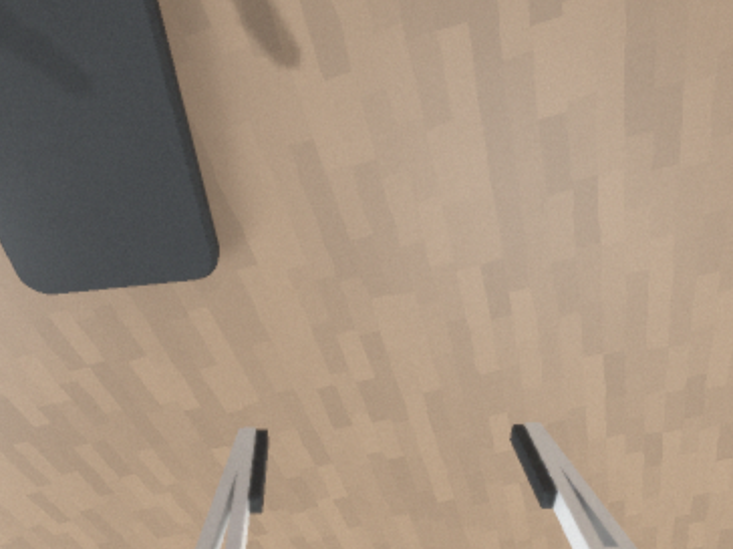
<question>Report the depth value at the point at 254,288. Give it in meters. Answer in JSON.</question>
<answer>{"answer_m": 0.206}</answer>
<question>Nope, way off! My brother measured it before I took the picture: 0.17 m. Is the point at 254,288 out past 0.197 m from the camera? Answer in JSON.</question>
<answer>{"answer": false}</answer>
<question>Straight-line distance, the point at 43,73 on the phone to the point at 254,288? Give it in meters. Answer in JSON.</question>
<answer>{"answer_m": 0.08}</answer>
